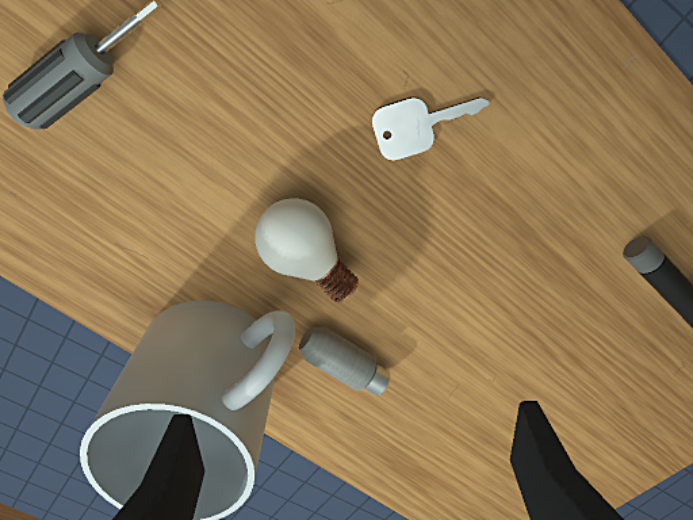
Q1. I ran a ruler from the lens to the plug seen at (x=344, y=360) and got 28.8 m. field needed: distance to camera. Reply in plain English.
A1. 28.8 m can't be right. It looks like about 28.8 centimetres.

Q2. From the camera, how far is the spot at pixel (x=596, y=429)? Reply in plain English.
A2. Maybe 33.4 centimetres.

